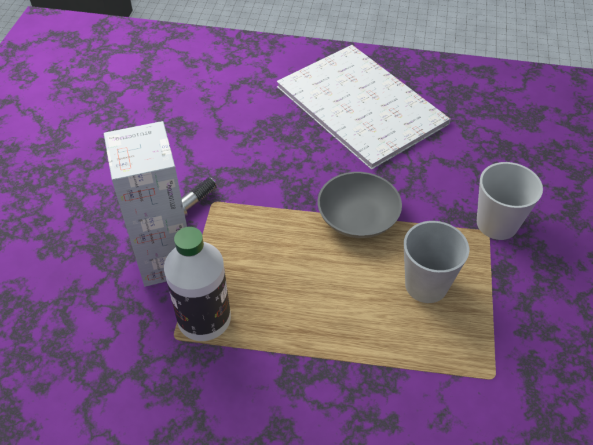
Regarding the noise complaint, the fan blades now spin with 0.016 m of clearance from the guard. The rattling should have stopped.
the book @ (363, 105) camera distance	1.09 m
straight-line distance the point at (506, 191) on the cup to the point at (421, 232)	0.17 m
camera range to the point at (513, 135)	1.06 m
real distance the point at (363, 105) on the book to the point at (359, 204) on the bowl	0.2 m
